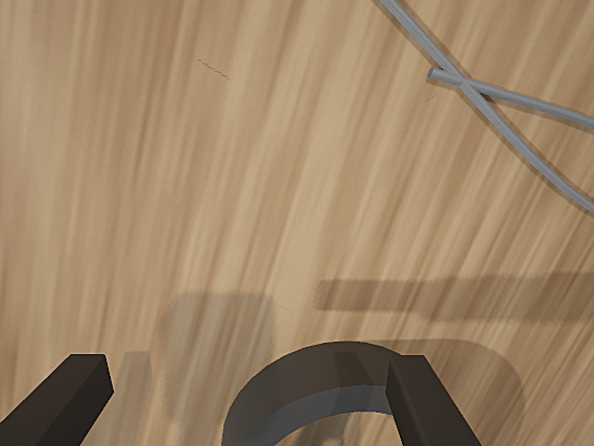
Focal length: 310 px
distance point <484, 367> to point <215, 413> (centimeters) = 12
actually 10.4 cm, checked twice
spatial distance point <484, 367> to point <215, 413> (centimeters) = 10.4
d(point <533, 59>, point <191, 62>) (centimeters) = 9.8
